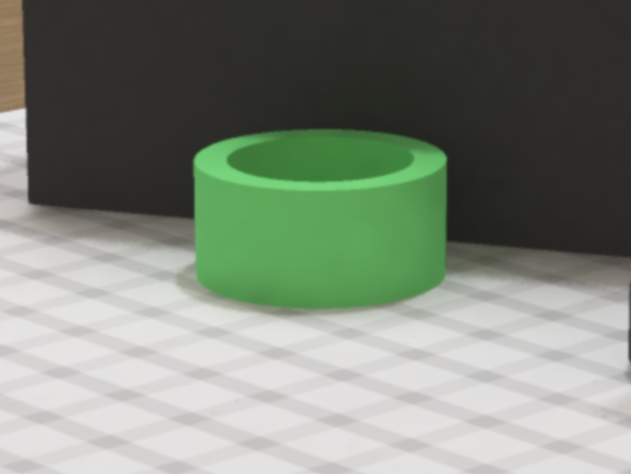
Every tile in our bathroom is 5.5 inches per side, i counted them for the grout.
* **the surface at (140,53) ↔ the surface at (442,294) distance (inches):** 7.4
